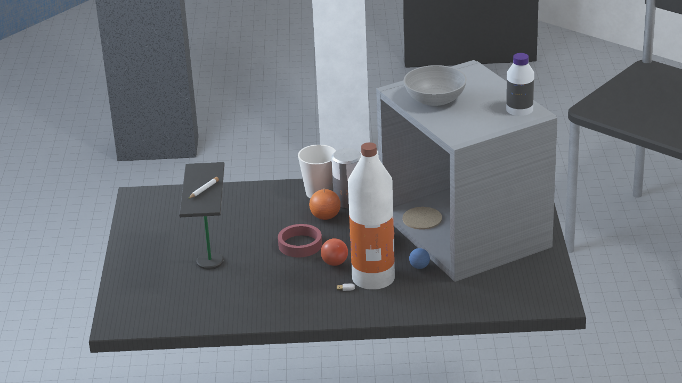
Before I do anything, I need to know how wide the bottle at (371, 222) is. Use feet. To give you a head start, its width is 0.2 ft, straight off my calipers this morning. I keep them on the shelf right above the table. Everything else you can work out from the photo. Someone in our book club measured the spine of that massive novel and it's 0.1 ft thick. 0.2 ft
